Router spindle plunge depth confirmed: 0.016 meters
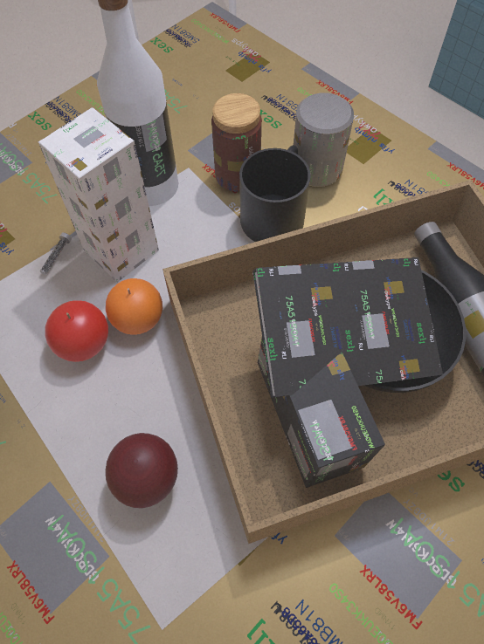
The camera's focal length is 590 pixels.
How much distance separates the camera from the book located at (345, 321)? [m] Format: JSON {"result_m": 0.611}
